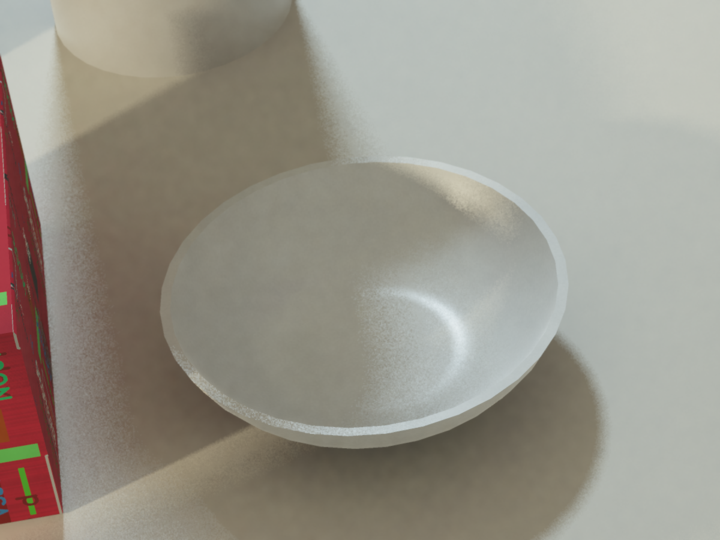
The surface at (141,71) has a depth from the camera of 75.7 centimeters.
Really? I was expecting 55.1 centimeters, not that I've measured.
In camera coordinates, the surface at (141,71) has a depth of 75.7 centimeters.
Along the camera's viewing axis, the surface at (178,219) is 70 centimeters out.
